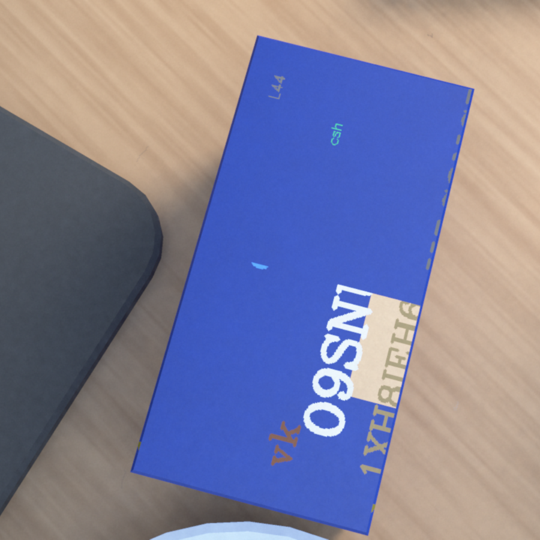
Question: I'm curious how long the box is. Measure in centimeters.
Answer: 13.3

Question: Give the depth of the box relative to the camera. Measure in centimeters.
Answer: 28.4

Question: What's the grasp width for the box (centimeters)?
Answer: 6.7

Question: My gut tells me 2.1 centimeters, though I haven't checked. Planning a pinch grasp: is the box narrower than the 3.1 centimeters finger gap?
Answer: no

